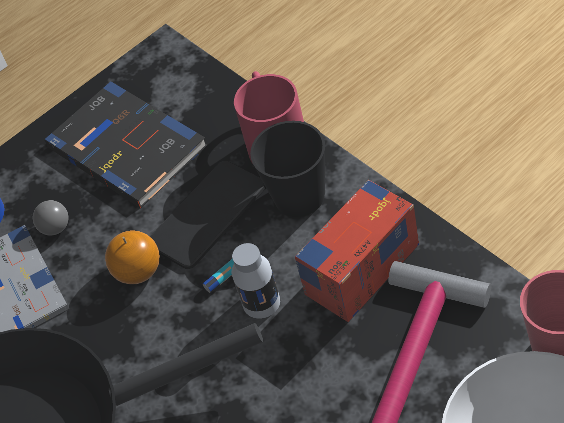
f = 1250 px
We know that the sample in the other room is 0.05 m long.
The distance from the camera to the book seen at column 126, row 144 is 1.59 m.
